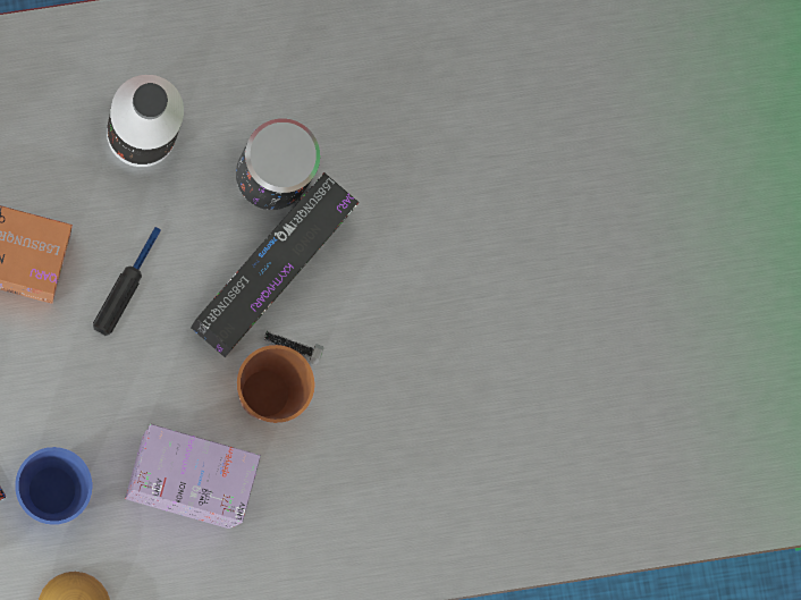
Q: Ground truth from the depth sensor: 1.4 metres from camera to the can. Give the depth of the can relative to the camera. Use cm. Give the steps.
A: Distance from the camera = 140.0 cm (given)
No estimate is needed, so the answer is 140.0 cm.
